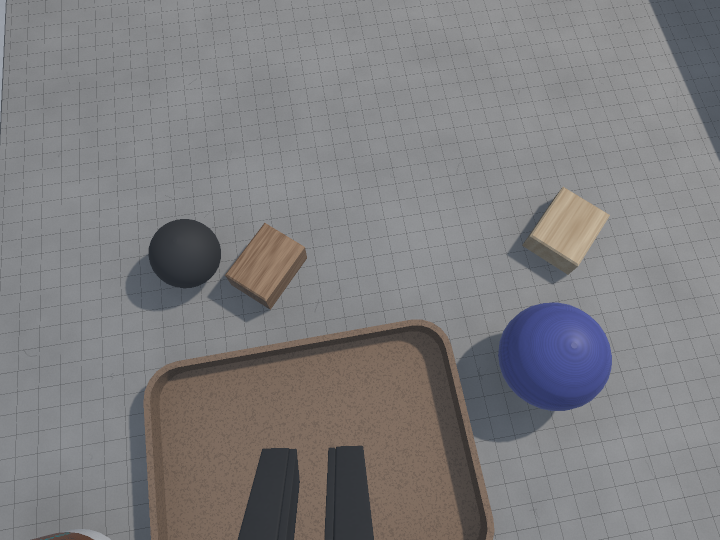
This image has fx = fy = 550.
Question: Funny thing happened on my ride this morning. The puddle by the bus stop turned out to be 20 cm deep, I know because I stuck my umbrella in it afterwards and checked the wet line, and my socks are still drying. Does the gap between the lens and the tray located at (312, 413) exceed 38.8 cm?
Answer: no

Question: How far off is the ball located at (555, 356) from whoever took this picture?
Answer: approx. 28.2 cm

